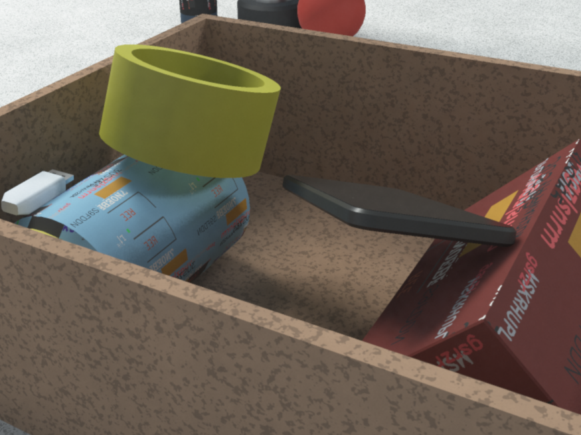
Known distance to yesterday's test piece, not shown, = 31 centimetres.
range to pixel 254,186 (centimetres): 59.4
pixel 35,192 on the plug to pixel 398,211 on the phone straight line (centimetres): 19.4
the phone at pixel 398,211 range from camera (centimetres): 31.7
